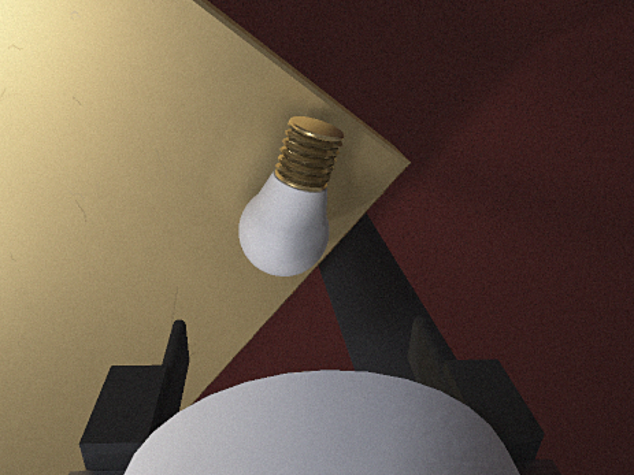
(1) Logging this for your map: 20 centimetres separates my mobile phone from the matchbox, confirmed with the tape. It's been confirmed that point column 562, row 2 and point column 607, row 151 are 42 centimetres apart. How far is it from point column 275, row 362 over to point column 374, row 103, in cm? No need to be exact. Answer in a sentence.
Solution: A string stretched from point column 275, row 362 to point column 374, row 103 would measure 80 centimetres.
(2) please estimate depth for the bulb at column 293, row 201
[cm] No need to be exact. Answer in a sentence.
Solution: The z-distance from the camera to the bulb at column 293, row 201 is 17 centimetres.
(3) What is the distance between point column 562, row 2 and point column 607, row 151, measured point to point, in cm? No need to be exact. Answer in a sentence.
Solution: The 3D distance between point column 562, row 2 and point column 607, row 151 comes to 42 centimetres.
